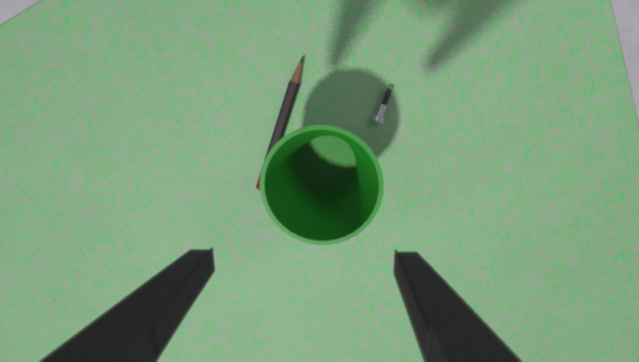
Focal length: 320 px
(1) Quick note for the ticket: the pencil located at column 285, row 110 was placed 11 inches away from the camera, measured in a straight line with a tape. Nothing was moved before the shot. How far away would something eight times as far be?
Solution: 88 inches.
